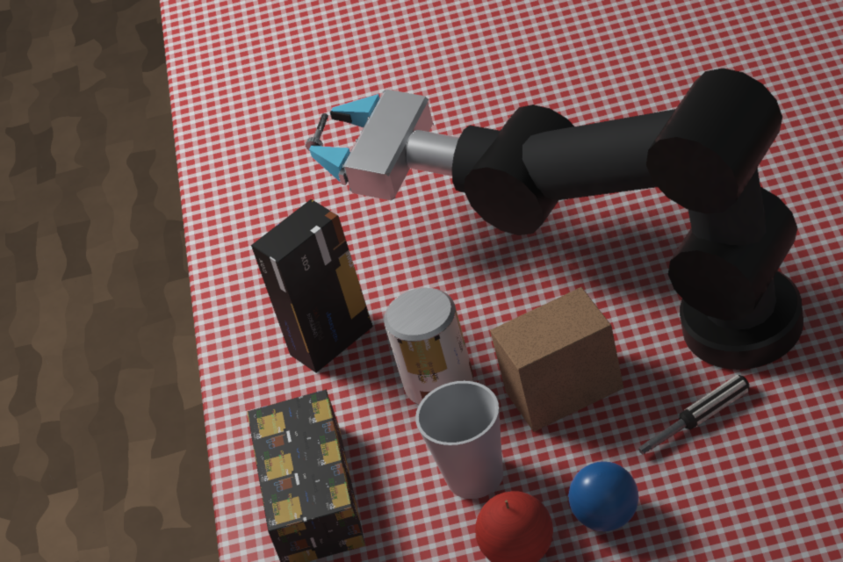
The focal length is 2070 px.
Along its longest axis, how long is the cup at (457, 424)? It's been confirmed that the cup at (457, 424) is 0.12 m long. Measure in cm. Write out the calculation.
Physical size: about 12.0 cm (from the question)
No estimate is needed, so the answer is 12.0 cm.
